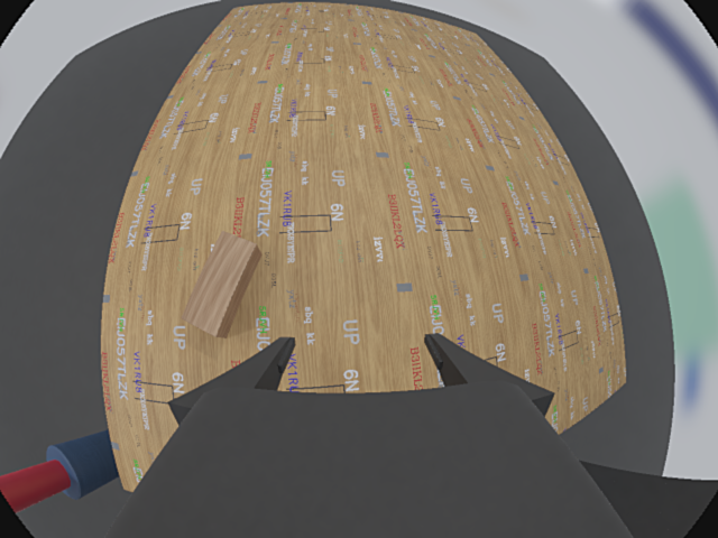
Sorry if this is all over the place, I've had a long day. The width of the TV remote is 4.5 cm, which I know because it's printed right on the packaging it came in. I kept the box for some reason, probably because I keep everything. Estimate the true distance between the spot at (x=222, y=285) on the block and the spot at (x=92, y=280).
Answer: roughly 137.7 cm
